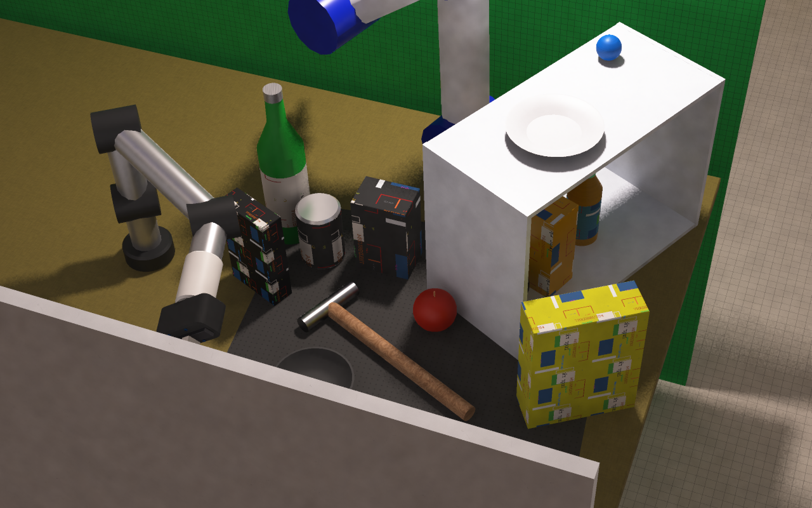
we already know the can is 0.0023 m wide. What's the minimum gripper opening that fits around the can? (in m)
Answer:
About 0.07 m, going by the photo. Is 0.0023 m a typo?
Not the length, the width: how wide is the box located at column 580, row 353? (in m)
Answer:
My estimate is 0.18 m.
